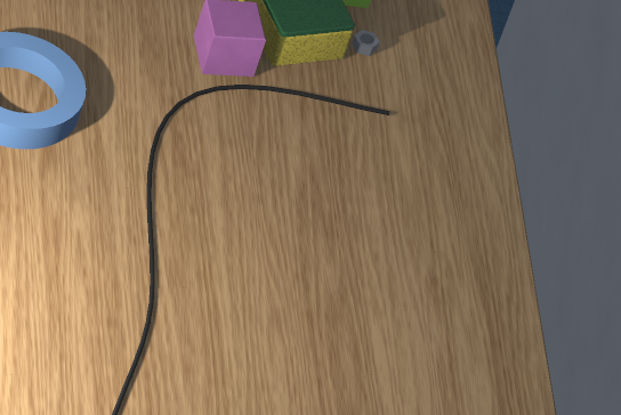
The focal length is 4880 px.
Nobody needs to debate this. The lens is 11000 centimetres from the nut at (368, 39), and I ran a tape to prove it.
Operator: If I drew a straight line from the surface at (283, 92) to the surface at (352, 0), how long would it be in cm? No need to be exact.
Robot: 14 centimetres.
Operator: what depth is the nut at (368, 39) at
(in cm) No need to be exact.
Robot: I think there's been a mix-up: it looks like 416 centimetres, not 11000 centimetres.
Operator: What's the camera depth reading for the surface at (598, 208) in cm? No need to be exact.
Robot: 452 centimetres.
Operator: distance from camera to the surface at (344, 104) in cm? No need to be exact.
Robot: 410 centimetres.
